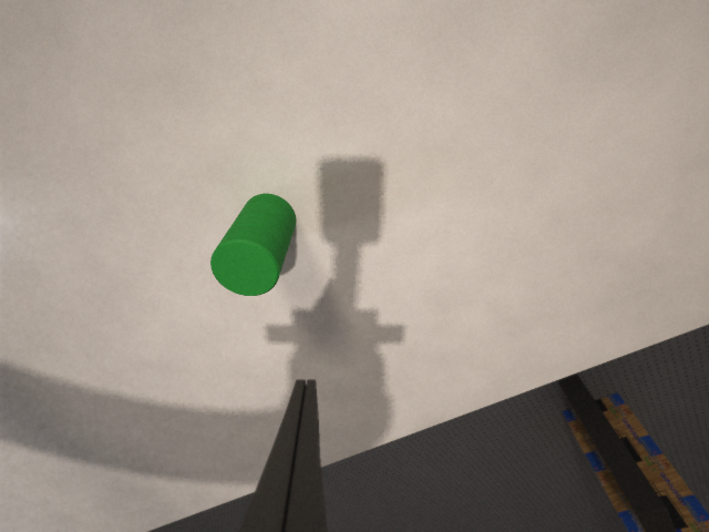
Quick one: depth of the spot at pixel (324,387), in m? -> 0.302 m.
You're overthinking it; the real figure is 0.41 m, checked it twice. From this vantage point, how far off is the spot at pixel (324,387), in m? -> 0.41 m.
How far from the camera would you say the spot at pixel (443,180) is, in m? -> 0.271 m.
